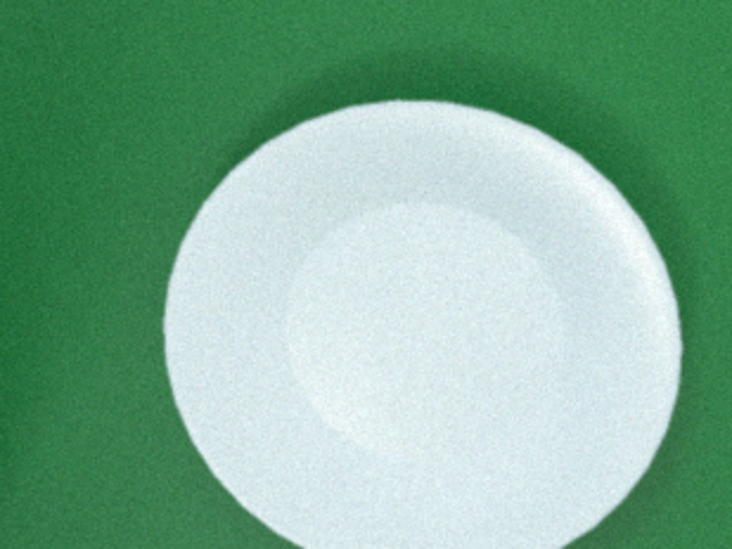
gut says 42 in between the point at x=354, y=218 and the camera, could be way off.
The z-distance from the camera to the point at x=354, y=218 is 14.6 in.
